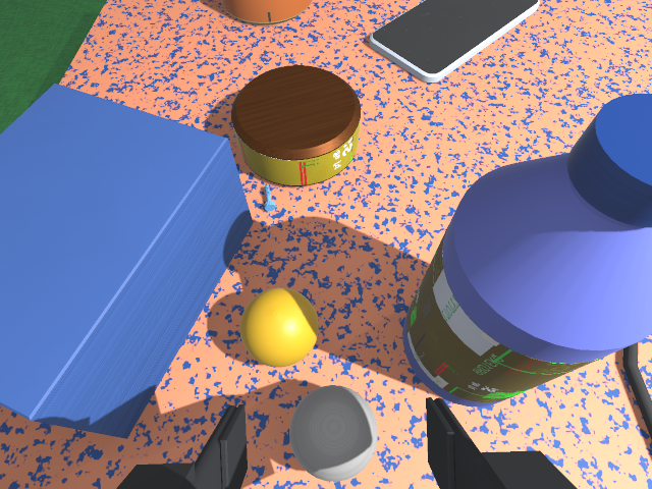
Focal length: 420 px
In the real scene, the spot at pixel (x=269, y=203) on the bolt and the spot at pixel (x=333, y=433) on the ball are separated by 146 millimetres, point to point.
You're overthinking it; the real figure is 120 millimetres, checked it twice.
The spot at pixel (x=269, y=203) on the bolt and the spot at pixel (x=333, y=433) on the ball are 120 millimetres apart.
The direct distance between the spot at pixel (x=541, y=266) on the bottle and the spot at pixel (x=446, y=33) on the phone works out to 246 millimetres.
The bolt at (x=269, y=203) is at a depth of 218 millimetres.
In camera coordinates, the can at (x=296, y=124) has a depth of 214 millimetres.
